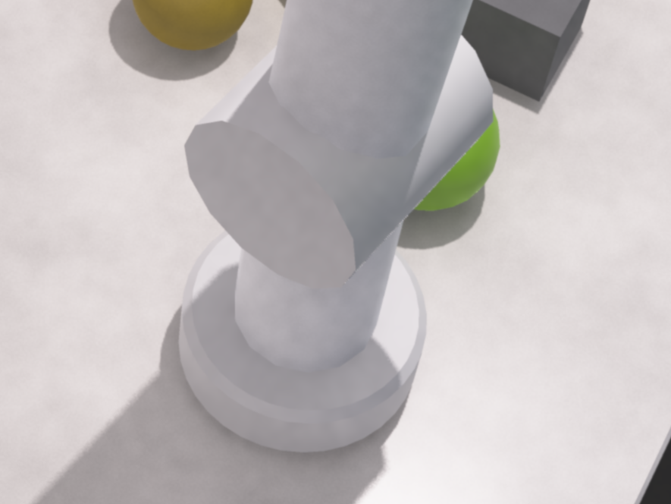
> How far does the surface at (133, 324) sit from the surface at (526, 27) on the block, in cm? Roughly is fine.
~22 cm
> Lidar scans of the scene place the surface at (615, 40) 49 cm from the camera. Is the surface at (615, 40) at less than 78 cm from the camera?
yes
